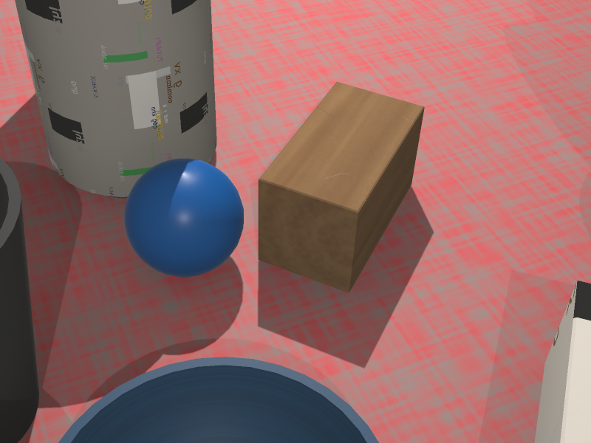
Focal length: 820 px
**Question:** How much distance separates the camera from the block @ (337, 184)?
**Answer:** Relative to the camera, the block @ (337, 184) sits at a depth of 0.282 meters.

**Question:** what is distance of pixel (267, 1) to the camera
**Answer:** The camera is separated from pixel (267, 1) by 0.458 meters.

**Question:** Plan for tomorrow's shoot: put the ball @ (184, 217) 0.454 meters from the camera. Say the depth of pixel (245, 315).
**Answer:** The depth of pixel (245, 315) is 0.291 meters.

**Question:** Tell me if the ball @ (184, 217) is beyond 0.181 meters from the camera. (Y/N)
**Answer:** Y.

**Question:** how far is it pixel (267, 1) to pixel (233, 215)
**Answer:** From pixel (267, 1) to pixel (233, 215) it is 0.212 meters.

